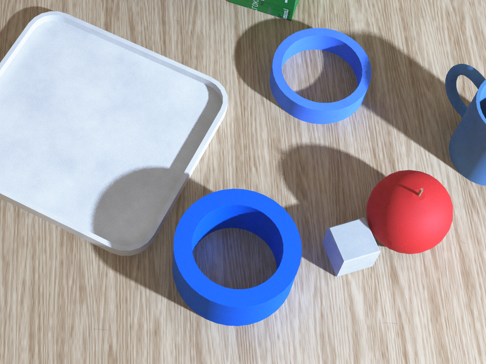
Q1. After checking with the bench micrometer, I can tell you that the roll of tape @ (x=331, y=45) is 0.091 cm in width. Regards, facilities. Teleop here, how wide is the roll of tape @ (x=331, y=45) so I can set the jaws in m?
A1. About 0.091 m, going by the photo. Is 0.091 cm a typo?

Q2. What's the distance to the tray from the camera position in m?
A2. roughly 0.895 m

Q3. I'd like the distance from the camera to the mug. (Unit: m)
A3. roughly 0.835 m

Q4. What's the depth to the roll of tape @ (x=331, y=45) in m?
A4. roughly 0.932 m

